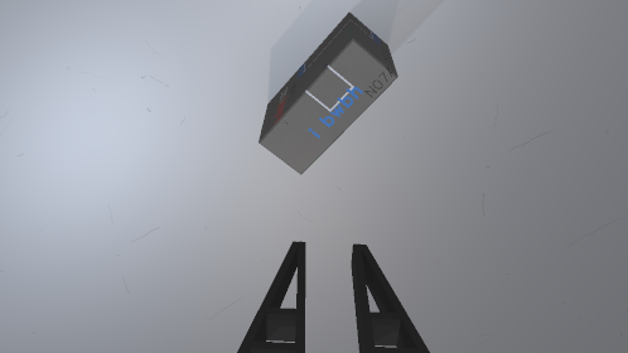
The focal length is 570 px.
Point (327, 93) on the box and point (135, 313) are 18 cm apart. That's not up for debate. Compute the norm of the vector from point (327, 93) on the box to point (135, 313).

18 cm.

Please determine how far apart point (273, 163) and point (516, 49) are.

About 11.3 cm.

